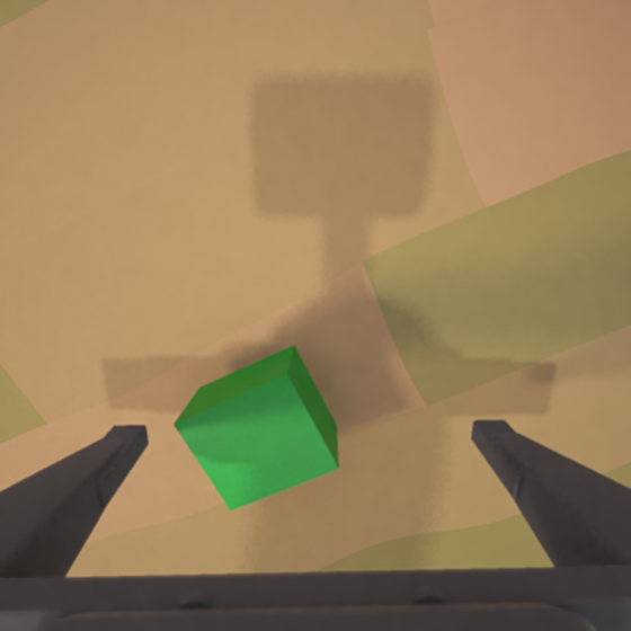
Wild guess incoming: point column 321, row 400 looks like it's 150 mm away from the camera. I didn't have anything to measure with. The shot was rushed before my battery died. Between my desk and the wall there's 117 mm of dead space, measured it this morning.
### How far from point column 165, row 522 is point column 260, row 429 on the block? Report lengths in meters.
0.083

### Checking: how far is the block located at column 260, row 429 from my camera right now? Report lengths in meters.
0.118

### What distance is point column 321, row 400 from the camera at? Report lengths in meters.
0.139

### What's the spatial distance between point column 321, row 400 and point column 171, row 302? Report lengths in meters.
0.065

